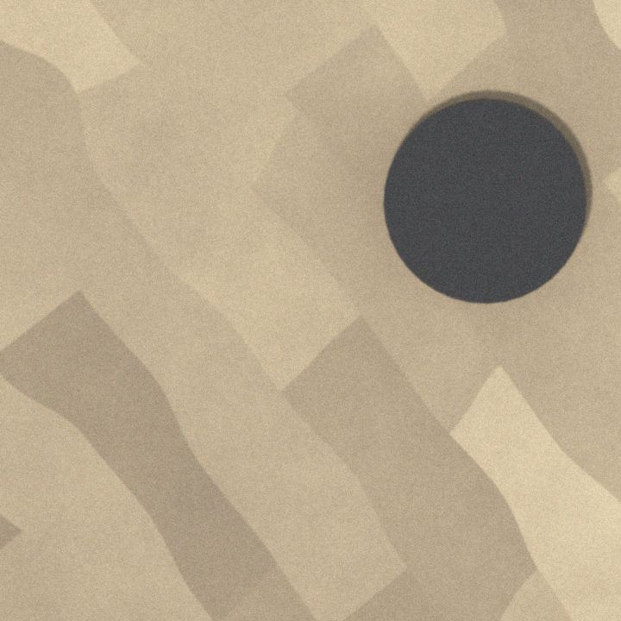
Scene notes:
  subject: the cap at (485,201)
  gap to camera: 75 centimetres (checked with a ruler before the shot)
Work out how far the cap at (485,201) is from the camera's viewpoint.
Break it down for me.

Distance ~ 75.0 cm (given)
There's nothing to calculate: the depth is 75.0 cm.
